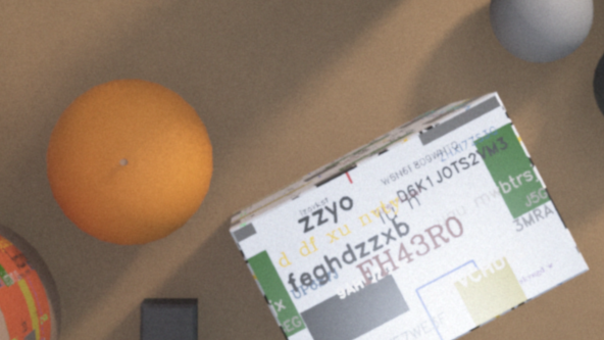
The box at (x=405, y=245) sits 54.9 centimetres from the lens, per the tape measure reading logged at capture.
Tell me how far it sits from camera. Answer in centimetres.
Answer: 54.9 centimetres
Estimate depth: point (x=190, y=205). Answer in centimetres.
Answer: 67.3 centimetres
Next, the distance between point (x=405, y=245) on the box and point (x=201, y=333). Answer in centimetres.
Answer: 19.2 centimetres
